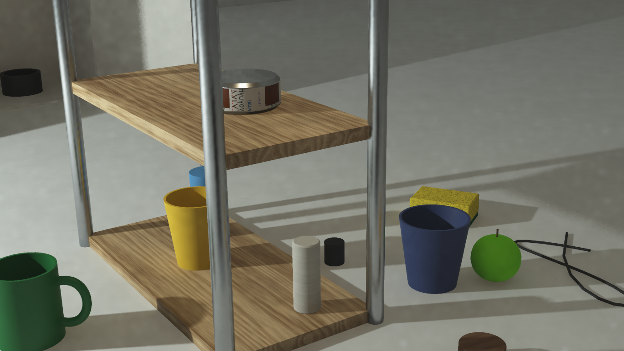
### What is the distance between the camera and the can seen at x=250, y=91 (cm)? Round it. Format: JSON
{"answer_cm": 91}

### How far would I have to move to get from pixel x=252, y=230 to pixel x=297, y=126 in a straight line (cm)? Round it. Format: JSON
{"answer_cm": 37}

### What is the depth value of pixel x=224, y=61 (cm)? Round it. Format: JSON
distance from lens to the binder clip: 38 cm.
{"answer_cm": 236}

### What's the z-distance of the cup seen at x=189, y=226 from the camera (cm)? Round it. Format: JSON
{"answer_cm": 102}

